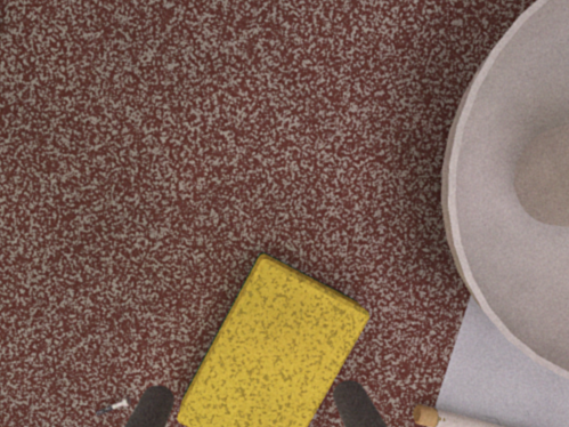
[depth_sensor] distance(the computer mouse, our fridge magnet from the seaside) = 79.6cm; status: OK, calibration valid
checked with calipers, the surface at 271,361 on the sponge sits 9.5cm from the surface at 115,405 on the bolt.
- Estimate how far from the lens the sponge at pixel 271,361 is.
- It's 19.9cm away.
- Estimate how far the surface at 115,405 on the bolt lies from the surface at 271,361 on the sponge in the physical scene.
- I get 9.5cm.
